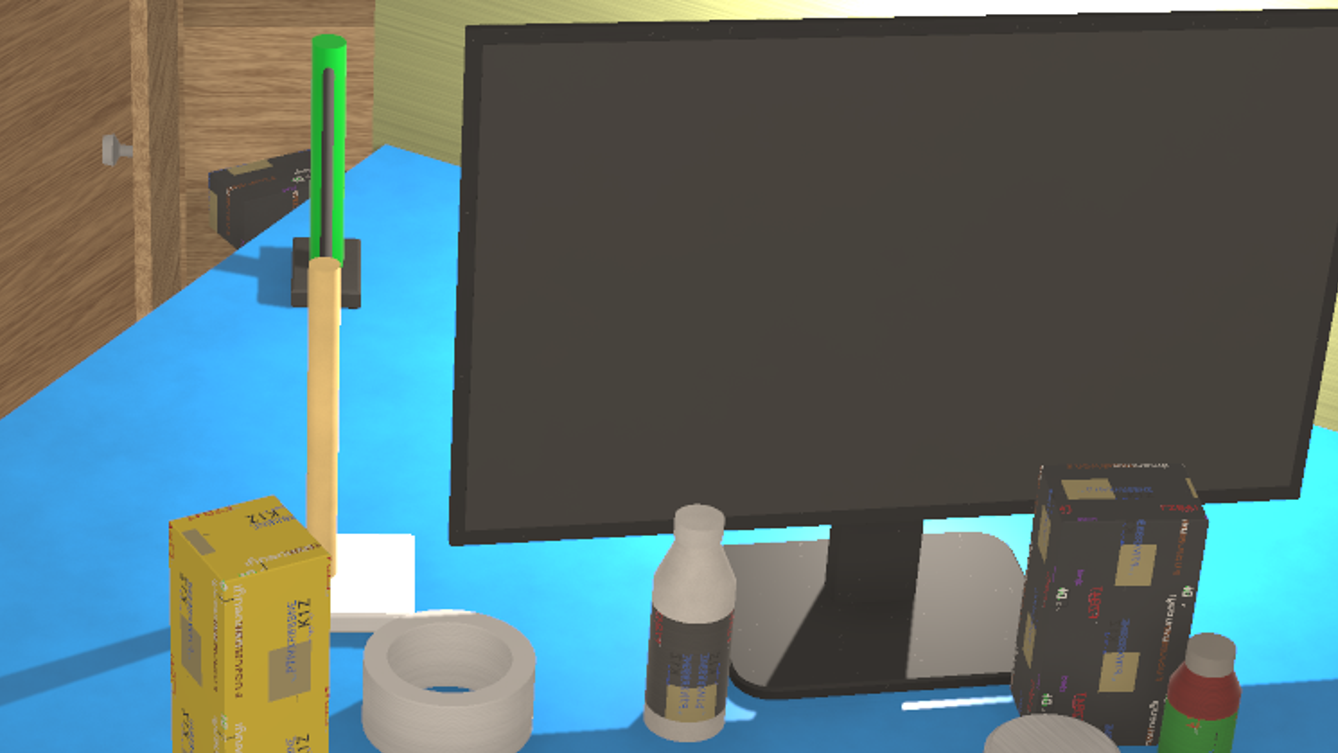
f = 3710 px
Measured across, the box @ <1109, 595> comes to 0.1 m.
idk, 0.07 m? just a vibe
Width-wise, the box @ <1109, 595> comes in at 0.1 m.
